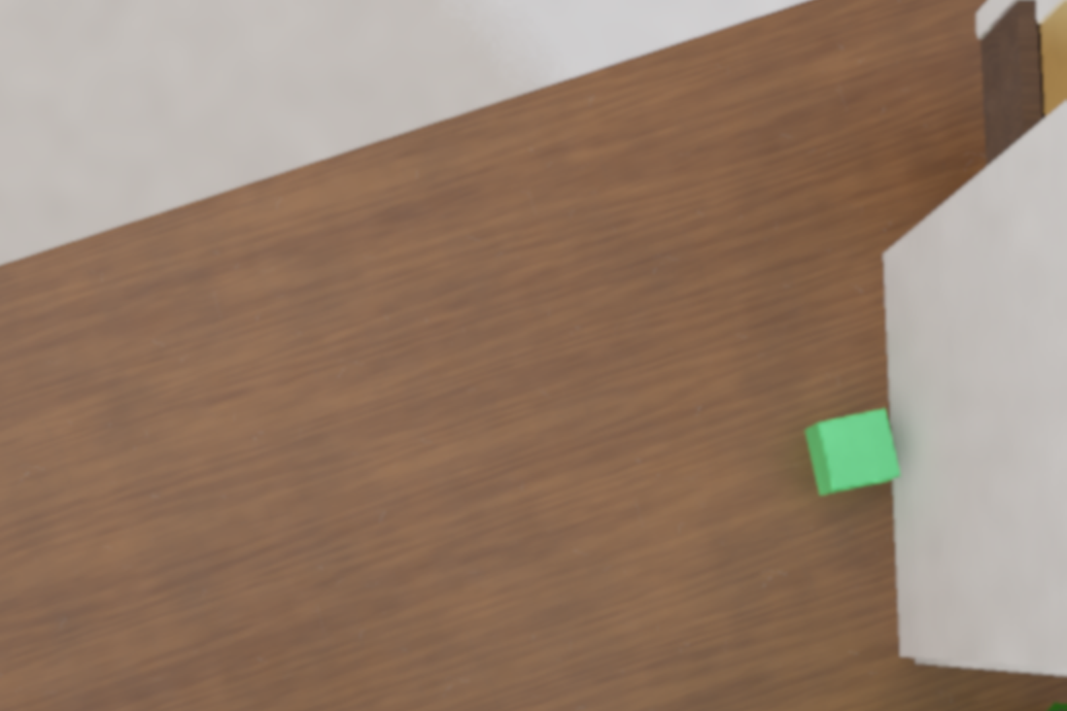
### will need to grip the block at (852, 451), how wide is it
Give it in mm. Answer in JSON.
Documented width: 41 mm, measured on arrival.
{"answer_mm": 41}

